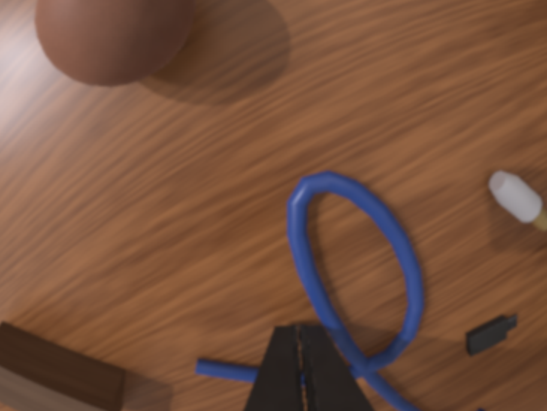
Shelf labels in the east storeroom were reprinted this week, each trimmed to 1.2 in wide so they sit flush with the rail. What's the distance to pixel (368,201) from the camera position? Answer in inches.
4.2 in.
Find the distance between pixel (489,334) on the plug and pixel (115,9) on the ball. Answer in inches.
7 in.
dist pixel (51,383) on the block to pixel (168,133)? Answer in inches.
4.4 in.
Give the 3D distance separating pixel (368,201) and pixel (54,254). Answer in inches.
4.7 in.
